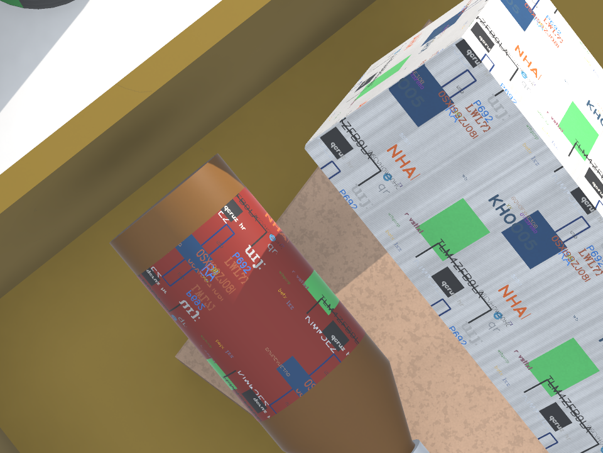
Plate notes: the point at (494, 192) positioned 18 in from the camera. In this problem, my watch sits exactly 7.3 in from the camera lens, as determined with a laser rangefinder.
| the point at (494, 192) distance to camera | 18 in |
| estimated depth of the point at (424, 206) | 18.3 in |
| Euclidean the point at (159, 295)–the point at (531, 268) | 4.2 in |
